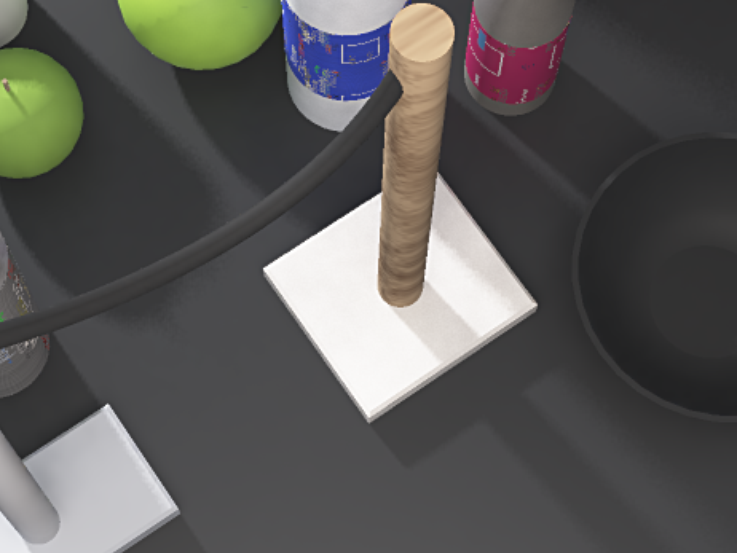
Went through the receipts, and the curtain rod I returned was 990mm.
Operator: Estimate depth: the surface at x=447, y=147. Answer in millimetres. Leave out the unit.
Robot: 1000
